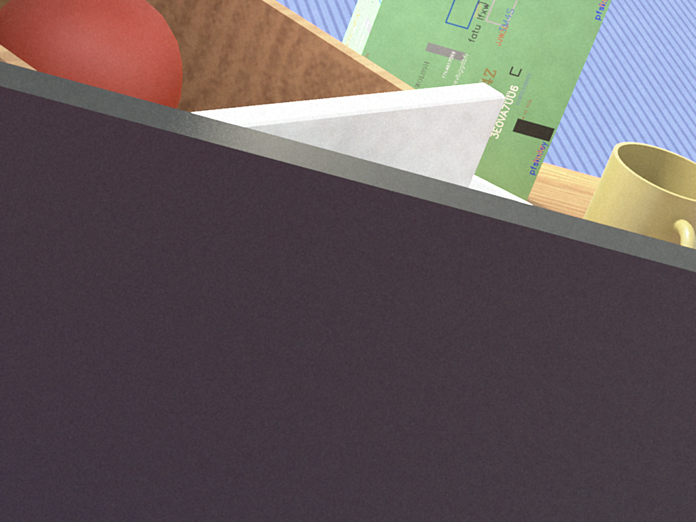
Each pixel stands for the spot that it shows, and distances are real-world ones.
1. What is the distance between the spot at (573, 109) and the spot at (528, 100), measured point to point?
I'd say 334.4 cm.
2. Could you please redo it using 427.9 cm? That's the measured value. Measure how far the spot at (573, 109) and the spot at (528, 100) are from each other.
That's given as 427.9 cm.
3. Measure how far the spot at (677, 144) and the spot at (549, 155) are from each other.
59.6 cm
